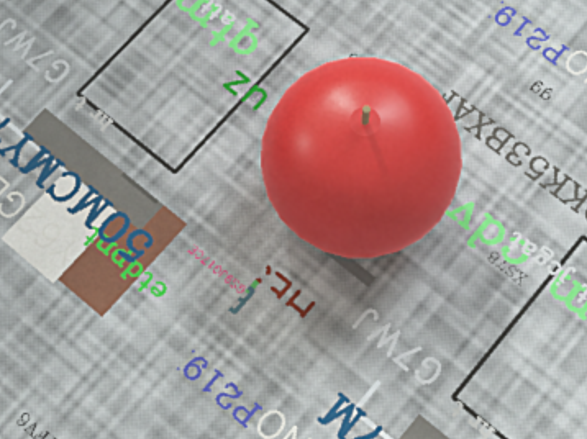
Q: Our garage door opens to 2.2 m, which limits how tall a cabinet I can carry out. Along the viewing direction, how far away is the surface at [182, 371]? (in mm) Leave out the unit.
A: 421
